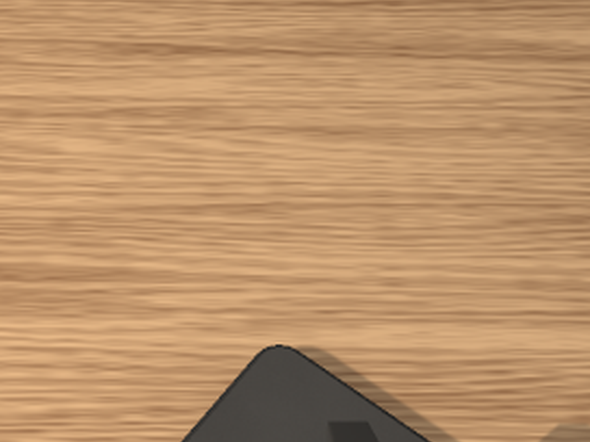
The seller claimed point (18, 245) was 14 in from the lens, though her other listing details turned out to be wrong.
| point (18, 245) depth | 11.8 in |
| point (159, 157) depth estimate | 12.9 in |
